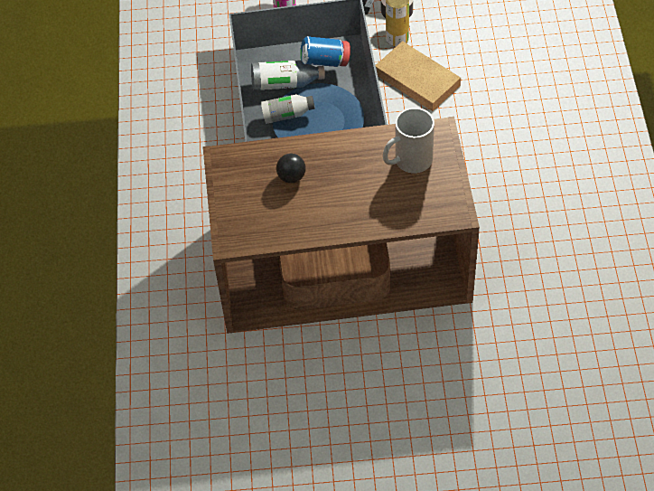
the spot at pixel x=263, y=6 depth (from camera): 3.31 metres
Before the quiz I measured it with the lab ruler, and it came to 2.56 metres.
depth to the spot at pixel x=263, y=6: 2.56 metres
